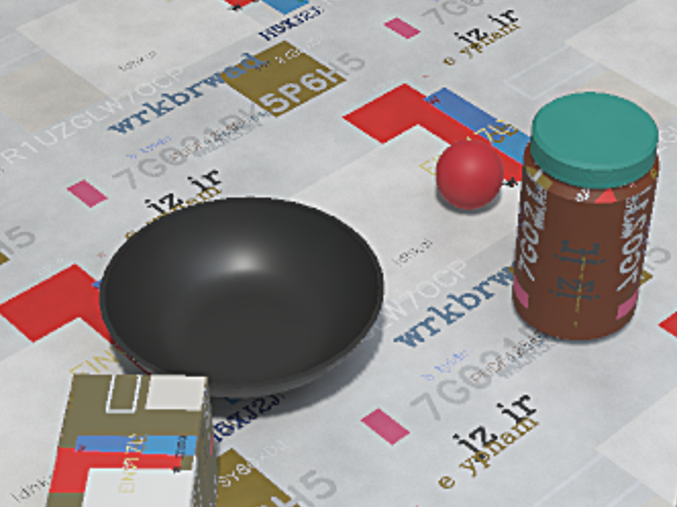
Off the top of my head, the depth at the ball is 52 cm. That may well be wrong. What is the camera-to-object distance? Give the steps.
Actual size ≈ 3.8 cm
Edge pixels: (445, 198), (492, 150)
Size in pixels = √((492 − 445)² + (198 − 150)²) = 67 px
Focal length ≈ 1580 px
Distance from the camera = focal length × actual size / size in pixels = 1580 × 3.8 / 67 = 89.6 cm
